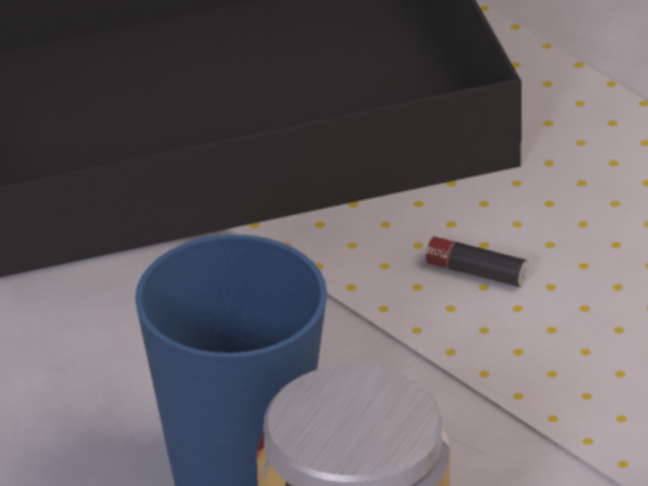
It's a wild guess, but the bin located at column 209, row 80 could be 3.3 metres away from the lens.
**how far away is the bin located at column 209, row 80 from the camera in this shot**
2.8 metres

